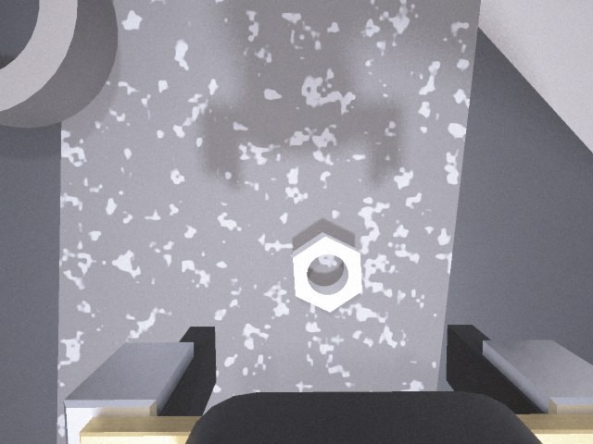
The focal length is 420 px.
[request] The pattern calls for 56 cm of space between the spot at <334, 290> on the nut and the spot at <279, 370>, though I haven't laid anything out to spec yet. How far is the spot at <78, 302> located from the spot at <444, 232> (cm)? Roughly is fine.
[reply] It's about 23 cm.
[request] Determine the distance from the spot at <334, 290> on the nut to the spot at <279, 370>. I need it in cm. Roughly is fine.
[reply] Around 7 cm.
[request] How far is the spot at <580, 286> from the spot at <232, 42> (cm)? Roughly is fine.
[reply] About 26 cm apart.
